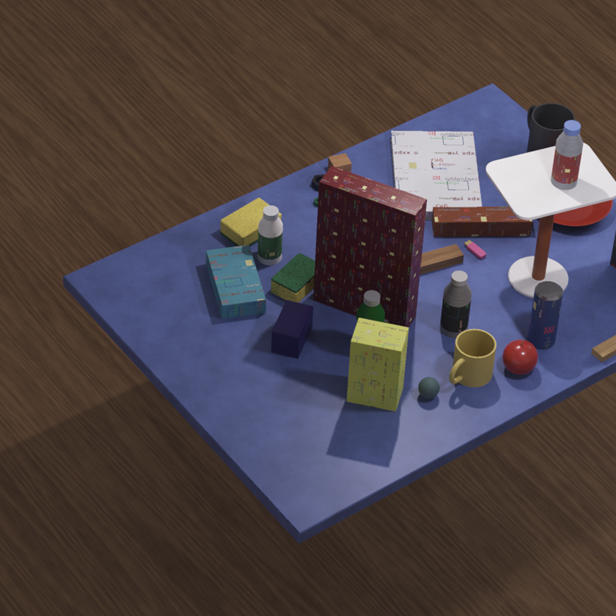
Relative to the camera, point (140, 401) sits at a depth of 16 feet.
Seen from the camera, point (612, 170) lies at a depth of 18.1 feet.
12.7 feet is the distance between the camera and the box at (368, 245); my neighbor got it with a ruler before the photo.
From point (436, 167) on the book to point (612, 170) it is 3.5 feet.
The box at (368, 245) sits 12.7 feet from the camera.
